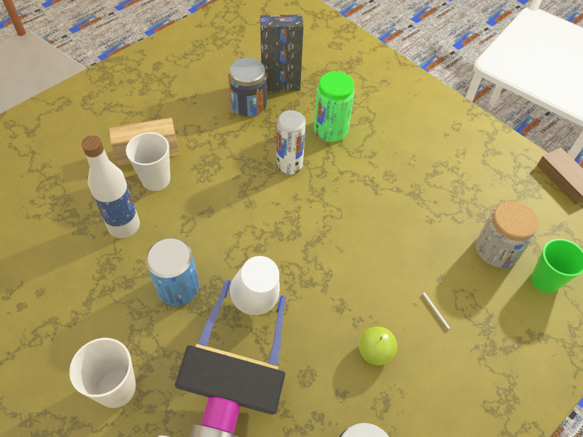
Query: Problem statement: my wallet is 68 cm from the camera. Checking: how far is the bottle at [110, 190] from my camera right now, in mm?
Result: 941
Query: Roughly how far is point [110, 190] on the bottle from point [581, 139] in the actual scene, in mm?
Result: 1502
